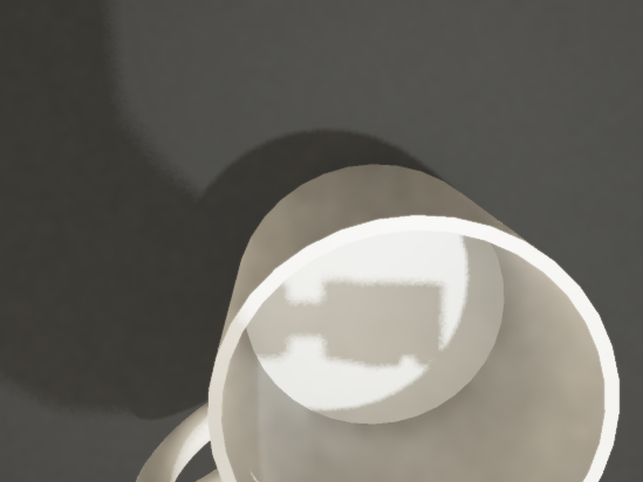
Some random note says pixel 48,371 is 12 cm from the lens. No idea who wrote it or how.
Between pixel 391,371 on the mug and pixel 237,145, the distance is 8.9 cm.
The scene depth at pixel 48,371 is 24.4 cm.
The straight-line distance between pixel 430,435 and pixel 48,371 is 12.7 cm.
